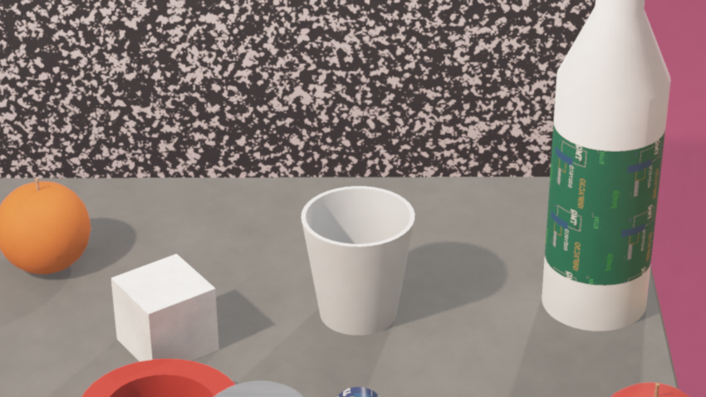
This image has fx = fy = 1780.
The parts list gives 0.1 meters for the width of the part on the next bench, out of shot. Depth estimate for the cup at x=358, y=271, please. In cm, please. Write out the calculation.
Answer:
Physical span ≈ 7.0 cm
Opposite edges: (311, 269), (408, 251)
Span in the image = √((408 − 311)² + (269 − 251)²) = 99 px
Distance = focal length × physical span ÷ span in the image = 1780 × 7.0 ÷ 99 = 125.9 cm
